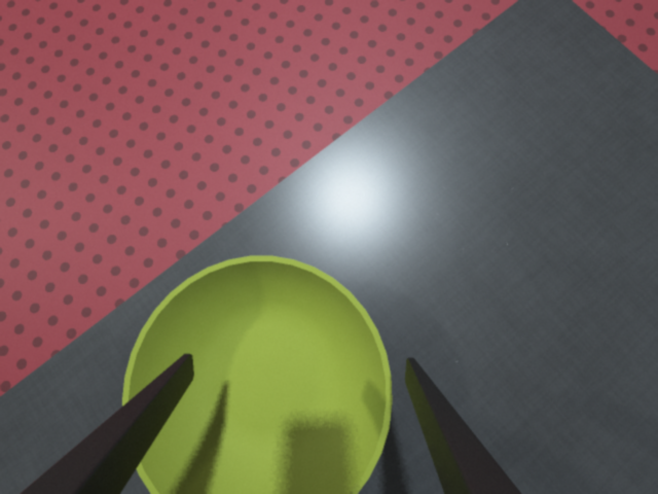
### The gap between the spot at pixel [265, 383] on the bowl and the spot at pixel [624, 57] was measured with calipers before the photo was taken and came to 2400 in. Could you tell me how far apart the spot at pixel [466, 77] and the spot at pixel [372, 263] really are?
5.7 in

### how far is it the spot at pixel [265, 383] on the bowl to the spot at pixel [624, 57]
That 2400 in doesn't fit this picture. I'd estimate 12.6 in.

